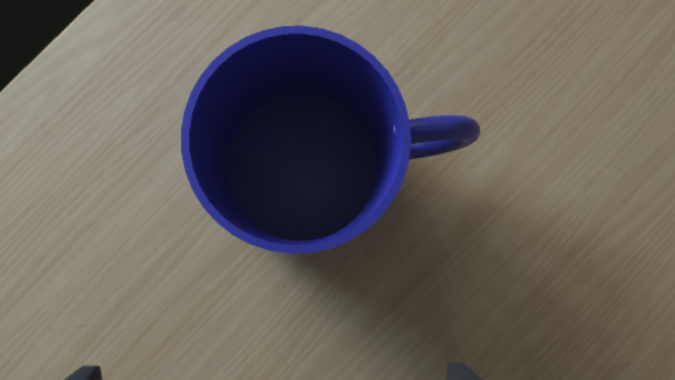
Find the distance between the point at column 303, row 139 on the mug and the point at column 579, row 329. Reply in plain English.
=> About 173 millimeters apart.
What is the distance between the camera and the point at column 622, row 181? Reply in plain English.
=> 363 millimeters.
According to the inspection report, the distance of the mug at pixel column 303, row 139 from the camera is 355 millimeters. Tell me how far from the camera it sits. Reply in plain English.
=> It's 355 millimeters away.
